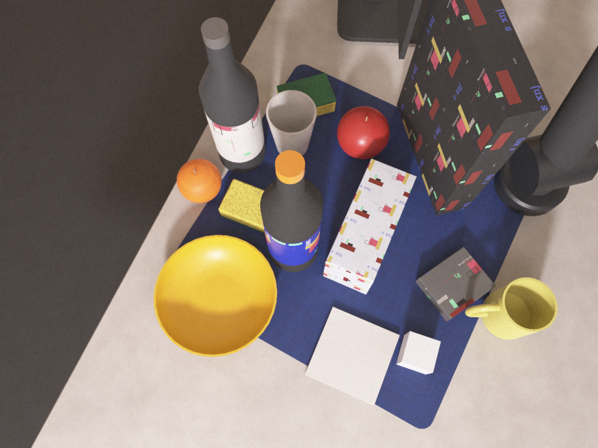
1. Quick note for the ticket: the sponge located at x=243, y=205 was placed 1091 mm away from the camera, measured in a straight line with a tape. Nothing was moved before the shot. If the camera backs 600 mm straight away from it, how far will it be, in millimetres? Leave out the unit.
1691
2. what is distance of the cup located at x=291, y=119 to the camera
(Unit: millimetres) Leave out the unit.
1151
